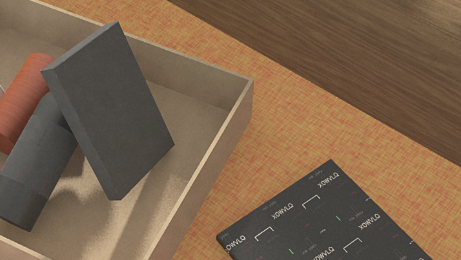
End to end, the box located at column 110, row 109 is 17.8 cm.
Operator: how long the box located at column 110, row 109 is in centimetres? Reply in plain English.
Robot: 17.8 cm, as you mentioned.
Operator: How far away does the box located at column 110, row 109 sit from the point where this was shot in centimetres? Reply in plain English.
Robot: The depth is 79.5 cm.
